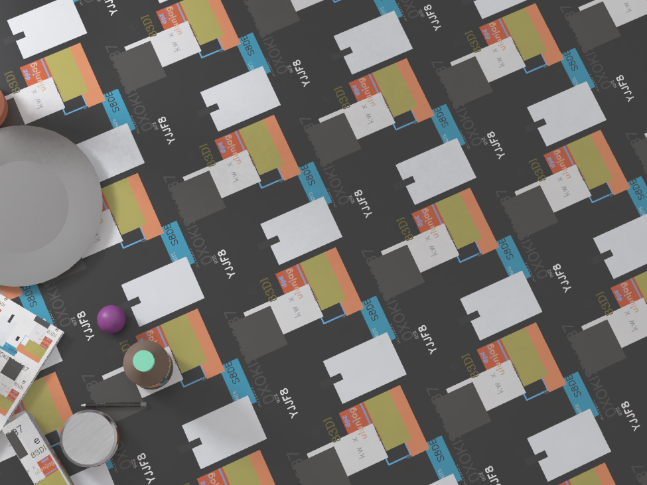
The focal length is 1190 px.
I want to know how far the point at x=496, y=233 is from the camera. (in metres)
I'd say 1.89 m.

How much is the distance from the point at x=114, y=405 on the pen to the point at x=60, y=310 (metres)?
Estimated: 0.17 m.

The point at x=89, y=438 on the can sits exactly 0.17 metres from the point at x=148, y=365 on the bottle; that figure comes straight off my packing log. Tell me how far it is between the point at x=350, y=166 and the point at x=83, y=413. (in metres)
I get 0.56 m.

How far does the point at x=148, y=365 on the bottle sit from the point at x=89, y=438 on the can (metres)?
It comes to 0.17 m.

